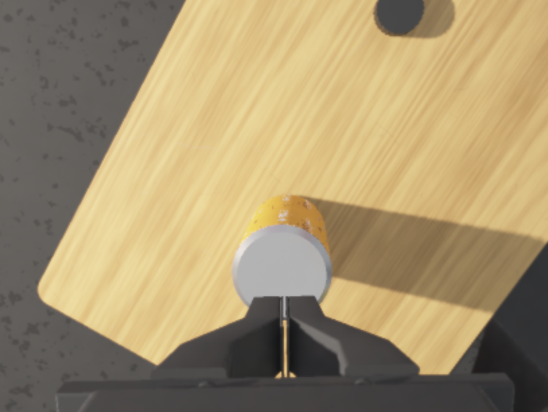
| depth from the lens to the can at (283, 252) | 318 millimetres |
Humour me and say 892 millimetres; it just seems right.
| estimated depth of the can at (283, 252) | 318 millimetres |
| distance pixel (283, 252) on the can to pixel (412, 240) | 165 millimetres |
